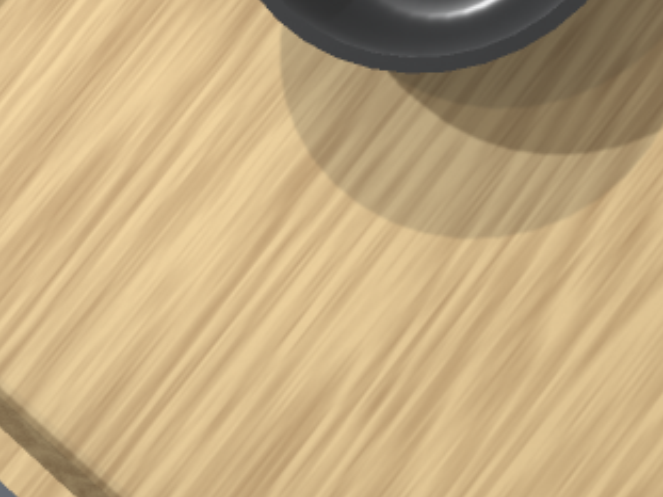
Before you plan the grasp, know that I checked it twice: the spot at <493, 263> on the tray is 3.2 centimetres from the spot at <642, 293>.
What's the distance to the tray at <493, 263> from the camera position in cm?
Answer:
Depth: 19.7 centimeters.
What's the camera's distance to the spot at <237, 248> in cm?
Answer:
21.1 centimeters from the camera.
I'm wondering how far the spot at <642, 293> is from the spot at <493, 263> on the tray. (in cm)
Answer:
I get 3.2 centimeters.
